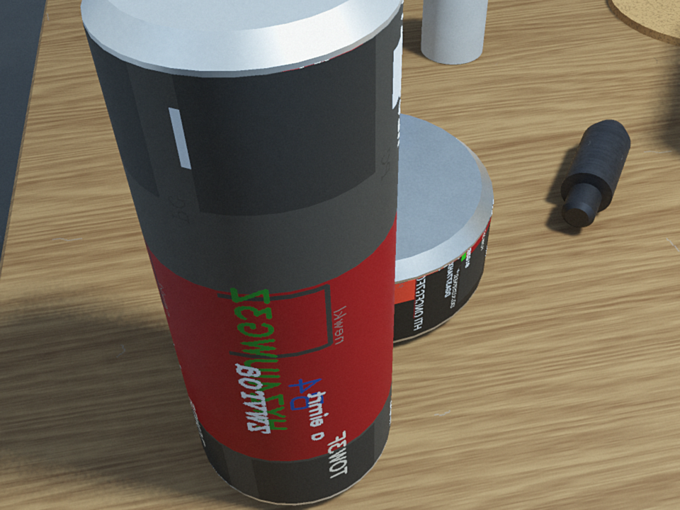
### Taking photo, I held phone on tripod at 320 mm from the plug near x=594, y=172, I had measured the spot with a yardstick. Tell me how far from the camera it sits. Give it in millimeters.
320 mm.

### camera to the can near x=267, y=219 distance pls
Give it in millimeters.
154 mm.

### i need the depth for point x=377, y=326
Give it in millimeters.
198 mm.

